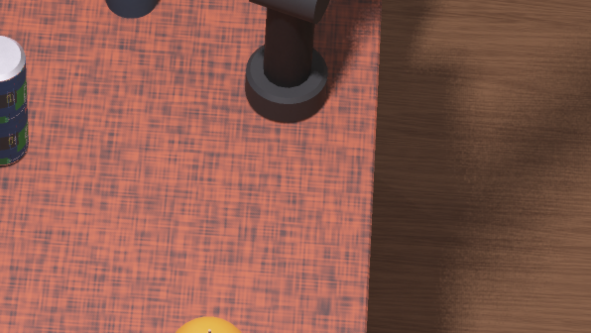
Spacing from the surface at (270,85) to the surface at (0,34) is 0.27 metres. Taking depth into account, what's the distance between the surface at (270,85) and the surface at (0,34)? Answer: 0.27 metres
